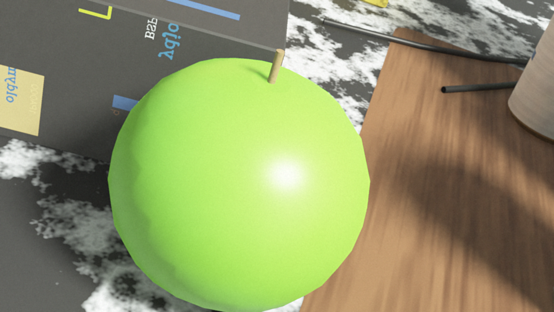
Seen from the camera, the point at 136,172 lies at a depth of 19.6cm.
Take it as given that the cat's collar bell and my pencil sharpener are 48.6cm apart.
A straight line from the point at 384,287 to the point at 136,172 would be 11.2cm long.
